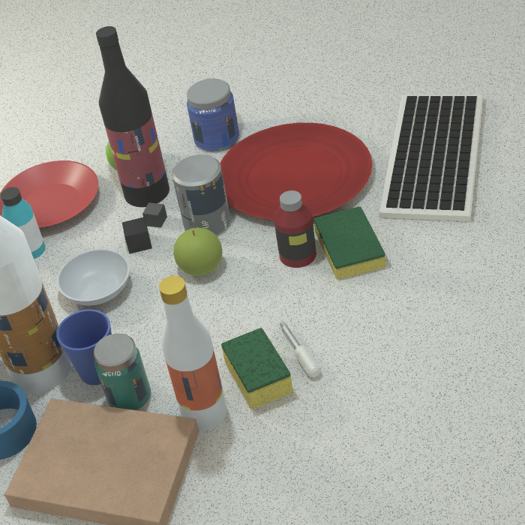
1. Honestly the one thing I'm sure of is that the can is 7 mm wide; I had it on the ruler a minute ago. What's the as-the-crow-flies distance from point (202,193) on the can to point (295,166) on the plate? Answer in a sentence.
My estimate is 22 centimeters.
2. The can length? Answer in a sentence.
I make the can about 11 centimeters.
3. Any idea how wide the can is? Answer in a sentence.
It looks closer to 7 centimeters, so I'd double-check that 7 mm.
